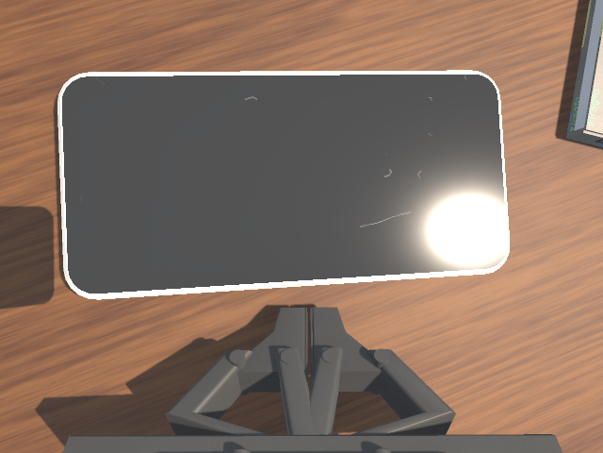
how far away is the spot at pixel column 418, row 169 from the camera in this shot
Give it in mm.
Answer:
148 mm.
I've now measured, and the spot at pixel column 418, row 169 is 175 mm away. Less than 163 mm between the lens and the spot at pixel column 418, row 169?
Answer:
Nope.
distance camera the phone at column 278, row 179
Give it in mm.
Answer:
168 mm.
